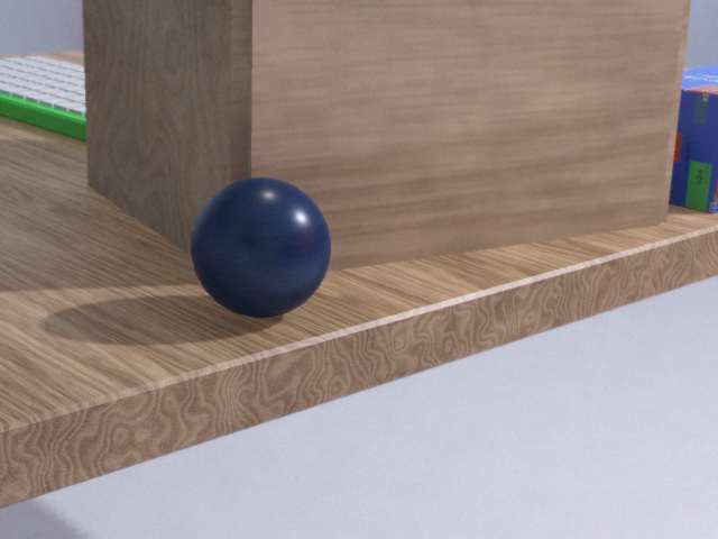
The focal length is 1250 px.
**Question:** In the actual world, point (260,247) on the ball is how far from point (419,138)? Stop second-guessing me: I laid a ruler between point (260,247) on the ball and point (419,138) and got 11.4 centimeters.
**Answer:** 11.4 centimeters

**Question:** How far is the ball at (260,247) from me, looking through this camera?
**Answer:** approx. 41.7 centimeters

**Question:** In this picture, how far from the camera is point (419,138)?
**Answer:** approx. 50.4 centimeters

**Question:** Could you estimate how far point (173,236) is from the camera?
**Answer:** approx. 52.8 centimeters

